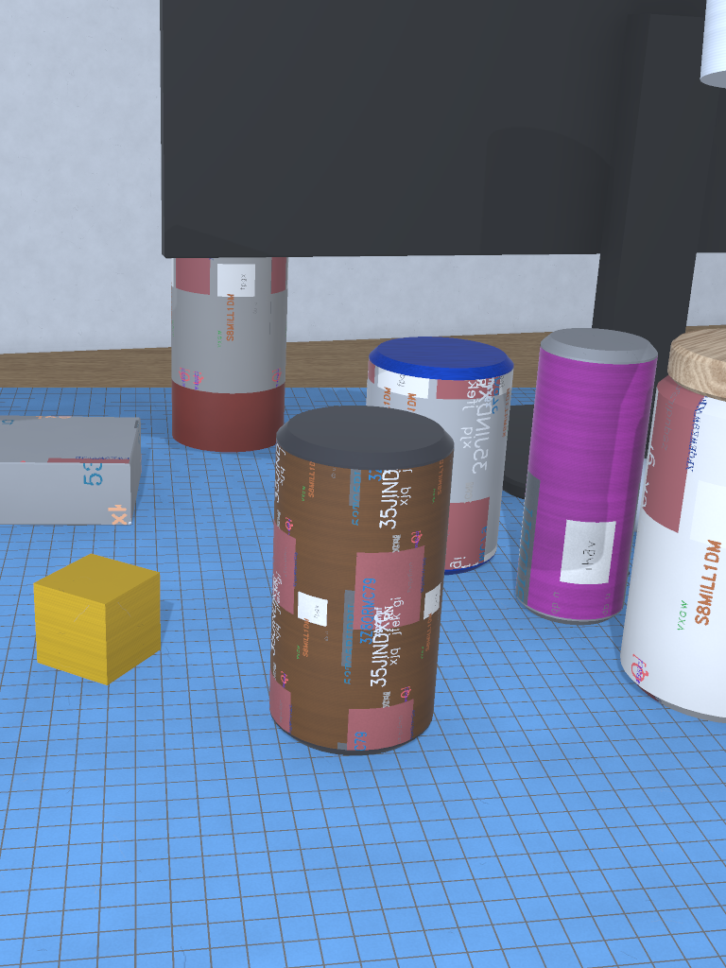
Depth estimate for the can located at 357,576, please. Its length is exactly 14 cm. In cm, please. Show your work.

True size = 14.0 cm (given)
Edge pixels: (350, 755), (367, 405)
Apparent size = sqrt((367 - 350)^2 + (755 - 405)^2) = 350 px
Focal length: about 1210 px
Depth = focal length * true size / apparent size = 1210 * 14.0 / 350 = 48.4 cm
